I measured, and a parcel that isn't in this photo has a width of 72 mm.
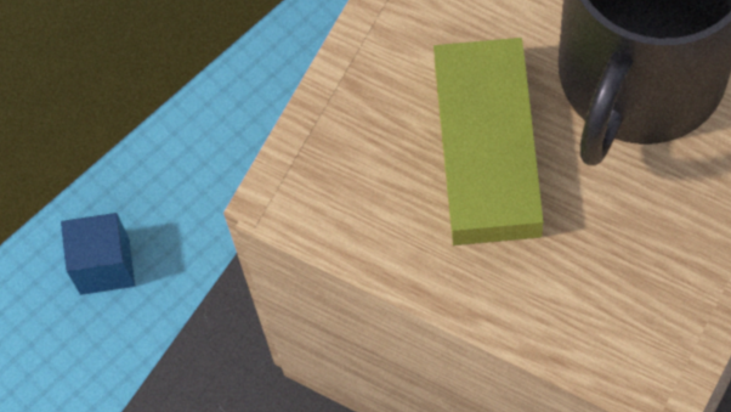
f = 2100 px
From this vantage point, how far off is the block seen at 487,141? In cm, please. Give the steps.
Real span ≈ 4.2 cm
Opposite edges: (443, 145), (532, 136)
Span in pixels = √((532 − 443)² + (145 − 136)²) = 89 px
Distance from the camera = focal length × real span / span in pixels = 2100 × 4.2 / 89 = 99.1 cm
